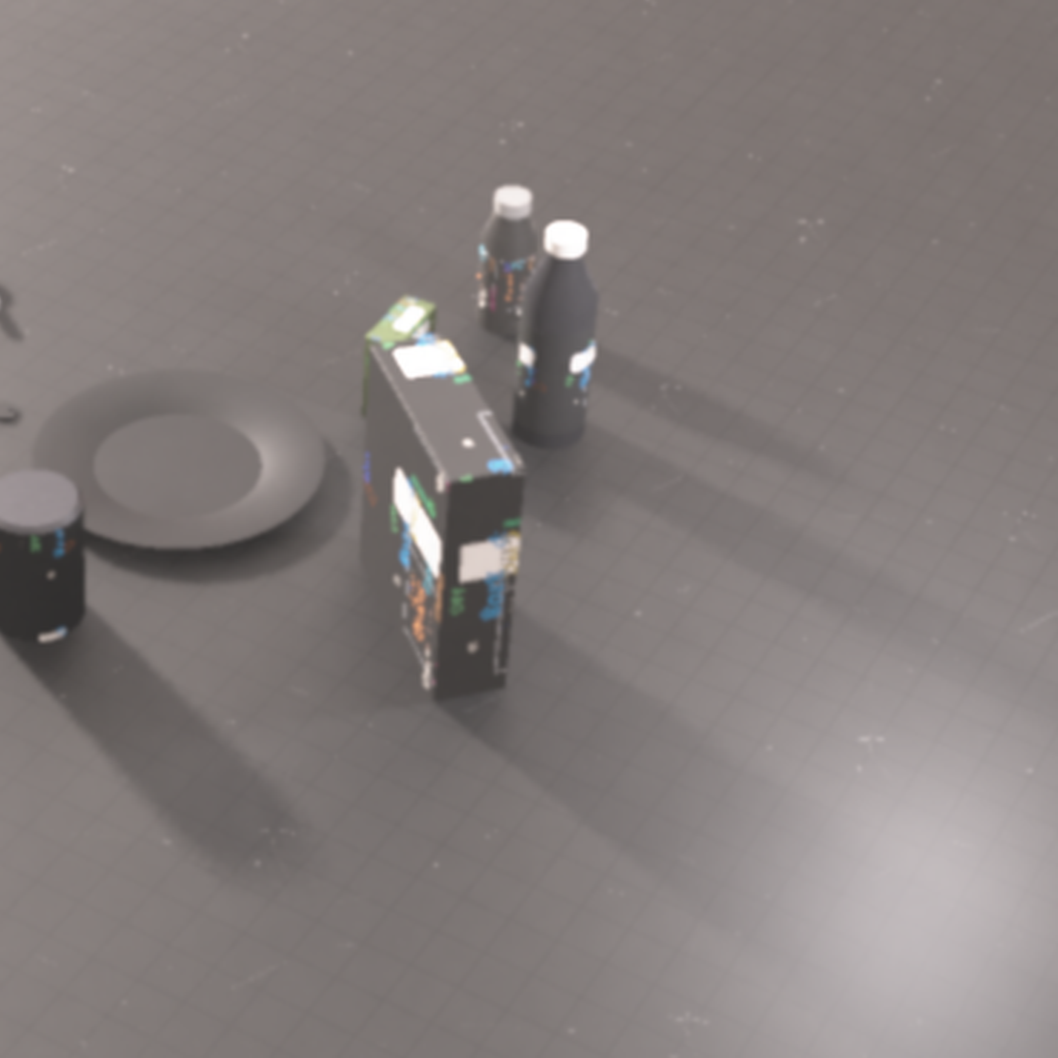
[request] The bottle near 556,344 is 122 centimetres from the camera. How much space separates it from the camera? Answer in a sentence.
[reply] The answer is 122 centimetres.
